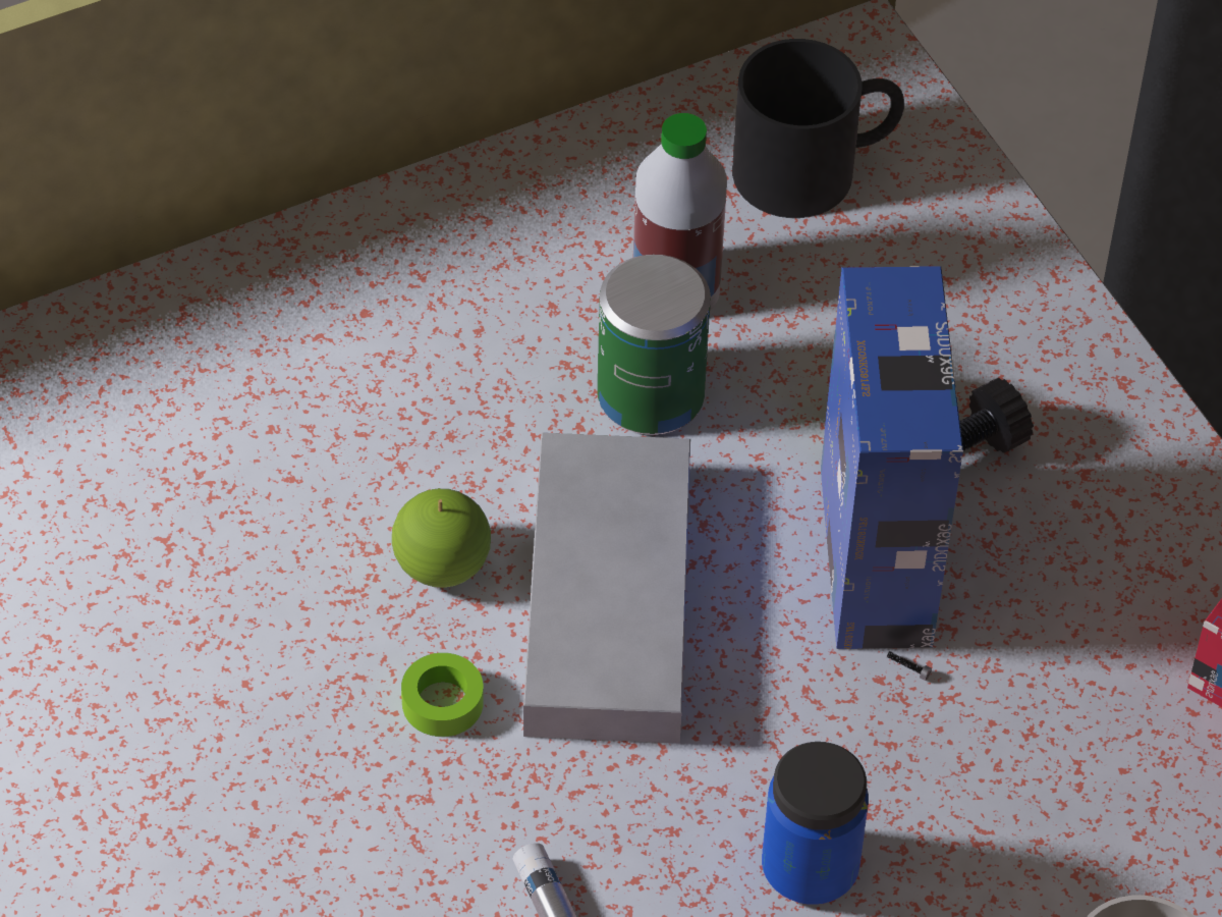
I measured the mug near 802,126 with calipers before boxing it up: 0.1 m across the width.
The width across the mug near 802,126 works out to 0.1 m.
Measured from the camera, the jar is 2.2 m away.
